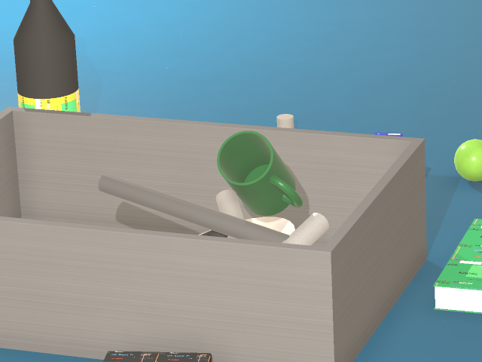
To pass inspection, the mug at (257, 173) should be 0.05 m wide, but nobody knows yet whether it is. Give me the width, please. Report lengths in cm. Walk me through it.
Distance from the camera ≈ 276.0 cm
Endpoints: (235, 192), (282, 160)
Apparent size = √((282 - 235)² + (192 - 160)²) = 57 px
Focal length ≈ 2230 px
Actual size = distance from the camera · apparent size / focal length = 276.0 · 57 / 2230 = 7.1 cm
